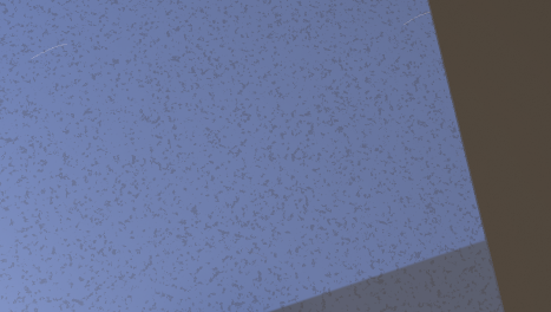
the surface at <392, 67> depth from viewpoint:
15.6 inches
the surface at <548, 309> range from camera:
44.8 inches
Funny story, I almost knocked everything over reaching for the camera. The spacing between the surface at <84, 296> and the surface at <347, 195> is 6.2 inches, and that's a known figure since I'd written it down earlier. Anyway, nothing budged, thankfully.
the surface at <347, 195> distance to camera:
14.6 inches
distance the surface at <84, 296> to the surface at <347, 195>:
6.2 inches
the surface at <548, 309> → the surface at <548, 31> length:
22.3 inches
